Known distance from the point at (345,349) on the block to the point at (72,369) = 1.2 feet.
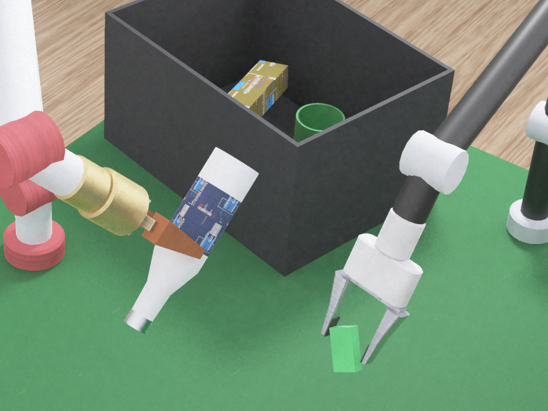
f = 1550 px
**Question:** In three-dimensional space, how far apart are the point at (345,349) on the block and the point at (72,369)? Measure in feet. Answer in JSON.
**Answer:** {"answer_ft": 1.2}

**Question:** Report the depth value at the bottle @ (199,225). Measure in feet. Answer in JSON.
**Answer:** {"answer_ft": 6.1}

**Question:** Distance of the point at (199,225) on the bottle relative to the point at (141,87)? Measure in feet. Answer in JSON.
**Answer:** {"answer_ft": 1.5}

